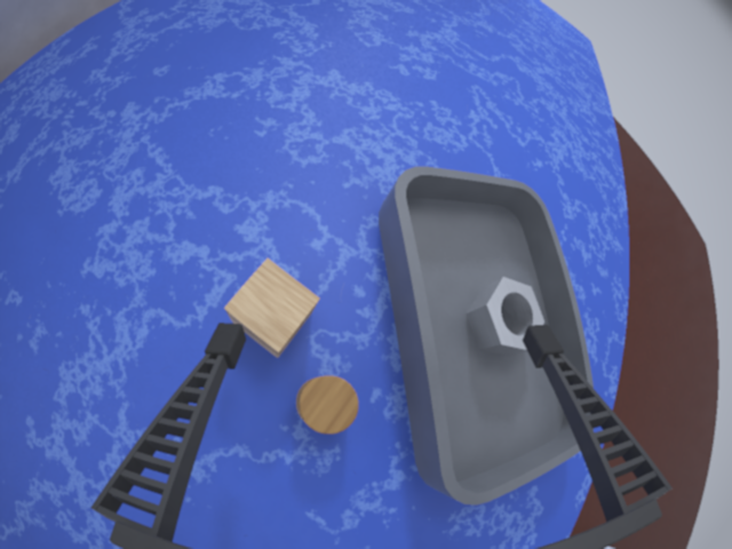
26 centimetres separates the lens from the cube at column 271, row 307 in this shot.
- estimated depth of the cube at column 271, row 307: 26 centimetres
